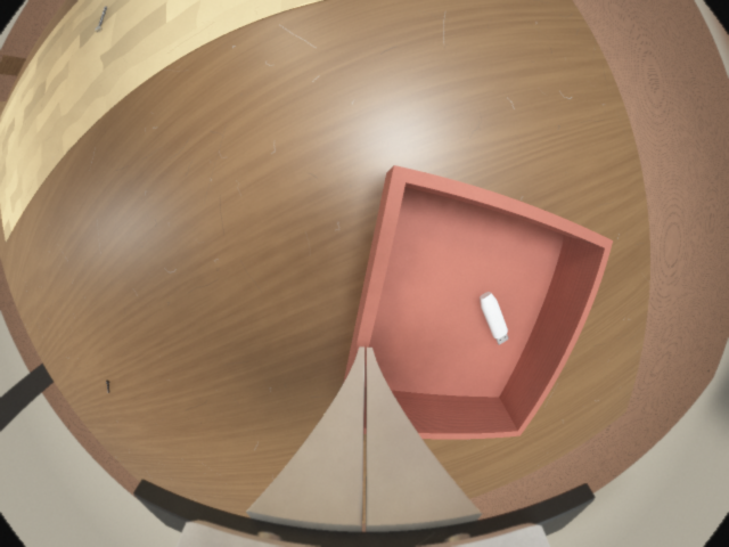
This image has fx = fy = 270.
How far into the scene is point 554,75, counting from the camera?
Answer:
about 11 cm
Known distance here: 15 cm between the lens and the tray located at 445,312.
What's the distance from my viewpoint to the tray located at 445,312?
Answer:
15 cm
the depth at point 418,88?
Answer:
about 11.6 cm
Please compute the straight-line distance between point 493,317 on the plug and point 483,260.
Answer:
about 3.4 cm
